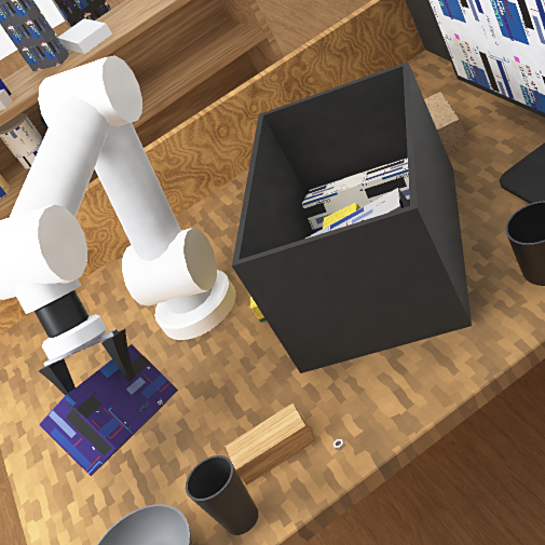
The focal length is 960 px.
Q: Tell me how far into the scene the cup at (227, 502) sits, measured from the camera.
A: 1.156 m.
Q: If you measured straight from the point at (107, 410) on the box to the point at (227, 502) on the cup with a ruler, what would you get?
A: 0.207 m.
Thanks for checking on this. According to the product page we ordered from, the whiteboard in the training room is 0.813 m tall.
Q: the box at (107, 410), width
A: 0.094 m.
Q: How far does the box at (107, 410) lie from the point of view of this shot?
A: 1.235 m.
